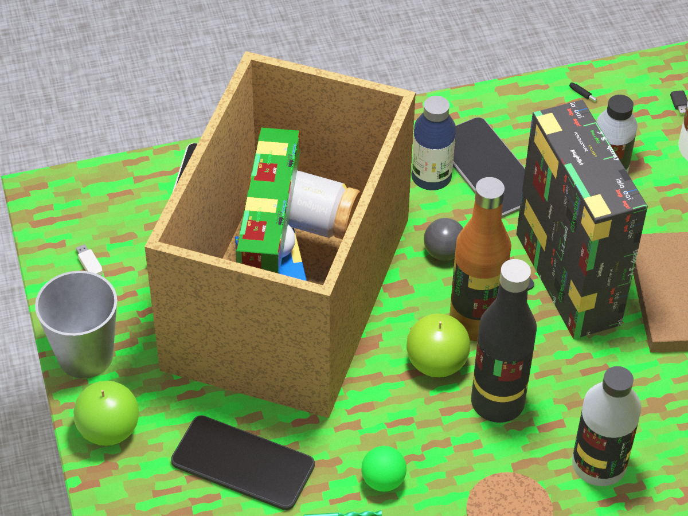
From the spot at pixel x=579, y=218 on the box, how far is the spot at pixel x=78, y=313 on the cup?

about 0.57 m

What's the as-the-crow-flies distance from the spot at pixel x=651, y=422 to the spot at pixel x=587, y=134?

about 0.32 m

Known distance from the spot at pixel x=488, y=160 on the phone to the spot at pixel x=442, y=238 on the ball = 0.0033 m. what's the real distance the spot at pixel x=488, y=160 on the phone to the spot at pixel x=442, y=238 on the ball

It looks closer to 0.17 m, so I'd double-check that 0.0033 m.

